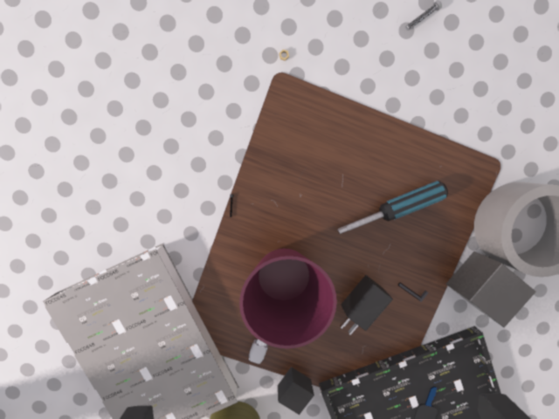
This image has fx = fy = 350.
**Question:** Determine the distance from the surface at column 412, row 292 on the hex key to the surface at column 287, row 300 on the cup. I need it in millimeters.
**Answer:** Estimated: 147 mm.

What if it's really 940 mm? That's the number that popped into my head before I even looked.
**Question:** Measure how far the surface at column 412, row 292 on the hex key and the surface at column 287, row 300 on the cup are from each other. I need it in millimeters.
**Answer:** About 147 mm, straight-line.

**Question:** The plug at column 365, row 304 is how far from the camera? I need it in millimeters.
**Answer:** 379 mm from the camera.

